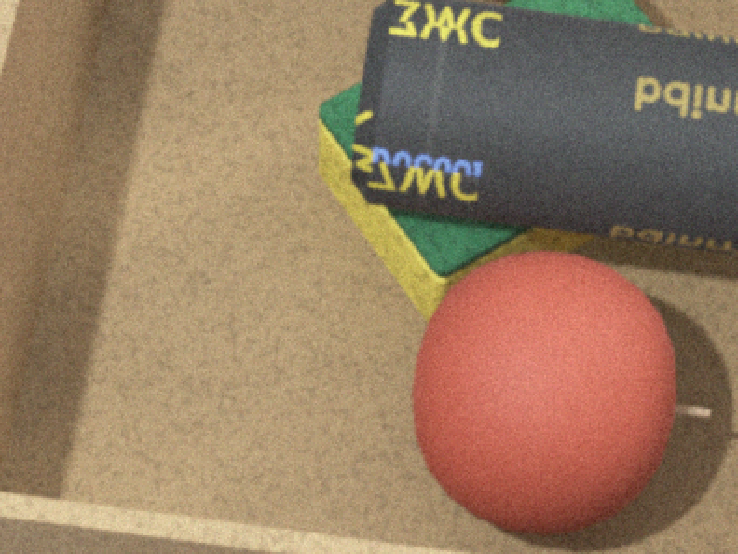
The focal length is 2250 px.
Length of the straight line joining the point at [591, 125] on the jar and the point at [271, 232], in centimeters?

About 13.1 cm, straight-line.

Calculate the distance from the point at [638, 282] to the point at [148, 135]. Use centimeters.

Estimated: 16.2 cm.

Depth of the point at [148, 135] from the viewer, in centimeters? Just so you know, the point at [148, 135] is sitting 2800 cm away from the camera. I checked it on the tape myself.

I think there's been a mix-up: it looks like 71.8 cm, not 2800 cm.

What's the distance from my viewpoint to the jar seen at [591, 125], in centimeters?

The depth is 61.2 cm.

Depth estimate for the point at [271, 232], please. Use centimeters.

70.3 cm from the camera.

